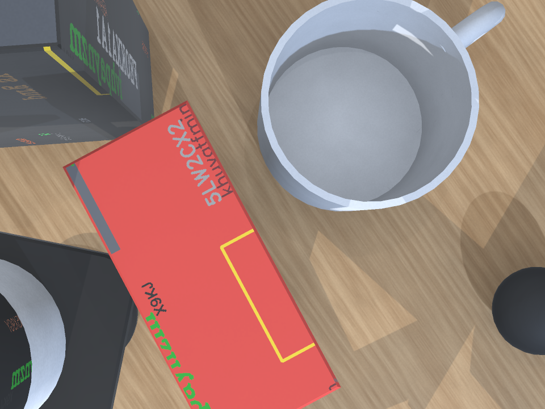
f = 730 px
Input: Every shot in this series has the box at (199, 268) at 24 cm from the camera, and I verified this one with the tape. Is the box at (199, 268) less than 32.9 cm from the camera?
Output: Yep.
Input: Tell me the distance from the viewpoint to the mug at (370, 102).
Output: 46.2 cm.
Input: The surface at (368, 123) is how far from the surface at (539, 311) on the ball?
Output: 14.8 cm.
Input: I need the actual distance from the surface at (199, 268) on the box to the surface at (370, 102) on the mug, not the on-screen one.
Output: 25.3 cm.
